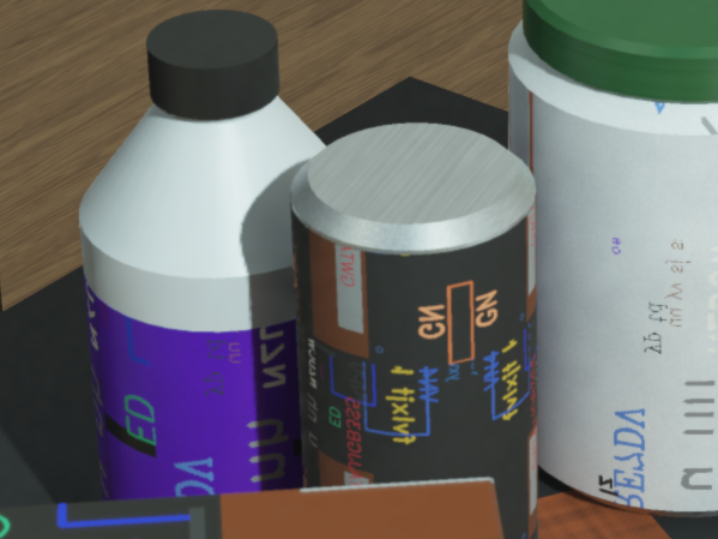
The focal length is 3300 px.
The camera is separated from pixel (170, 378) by 760 millimetres.
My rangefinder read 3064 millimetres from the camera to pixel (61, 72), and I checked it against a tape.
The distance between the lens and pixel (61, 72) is 3064 millimetres.
